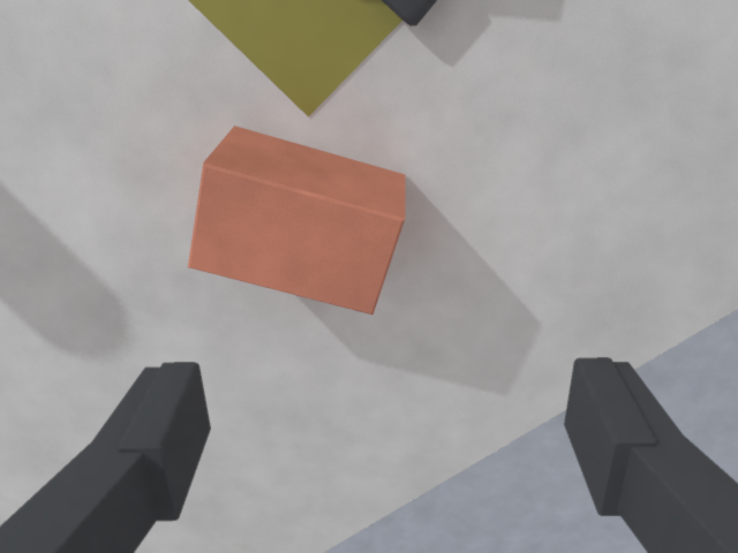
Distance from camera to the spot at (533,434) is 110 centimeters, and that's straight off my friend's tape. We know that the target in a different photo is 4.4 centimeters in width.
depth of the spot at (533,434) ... 110 centimeters
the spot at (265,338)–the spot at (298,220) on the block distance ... 10.6 centimeters
